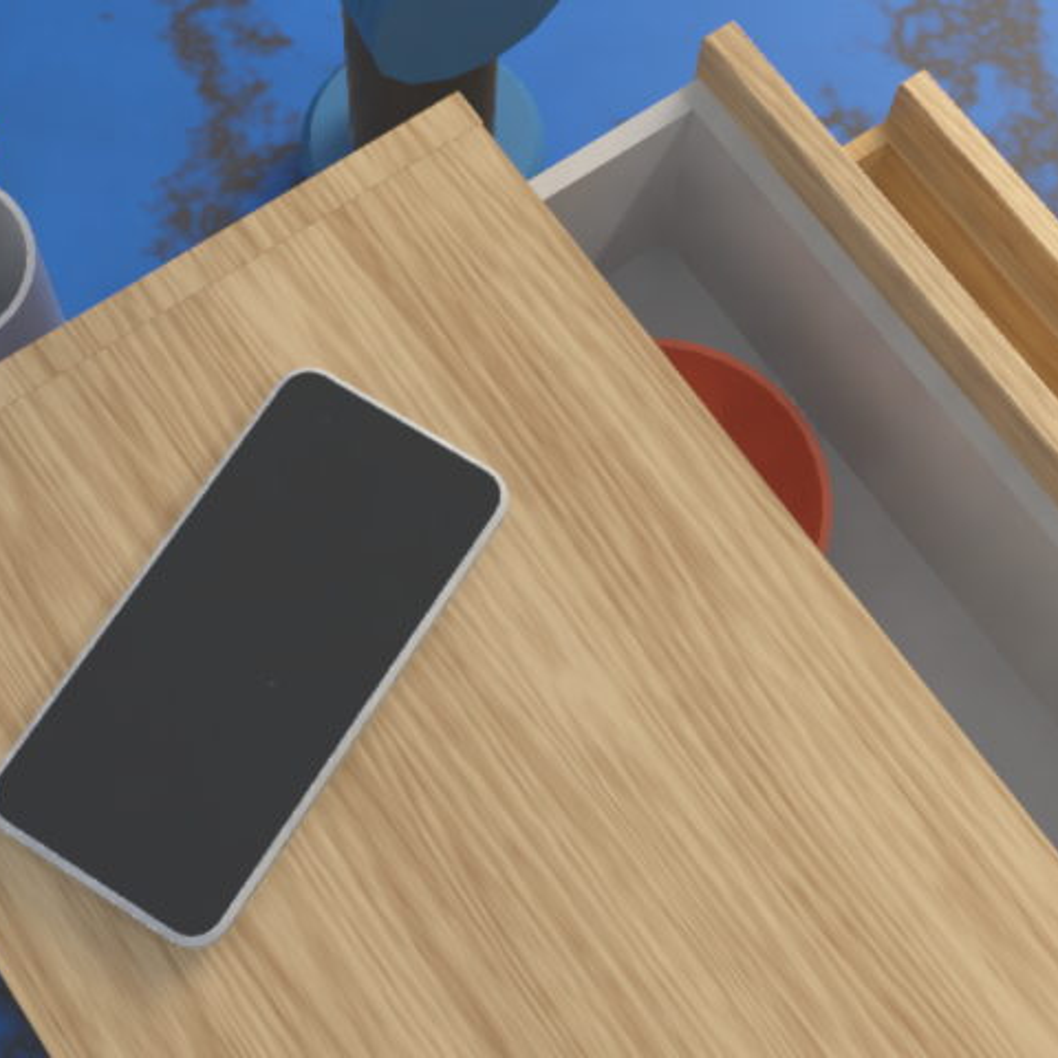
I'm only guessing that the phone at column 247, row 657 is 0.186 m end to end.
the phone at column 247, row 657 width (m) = 0.073
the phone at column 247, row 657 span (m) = 0.151
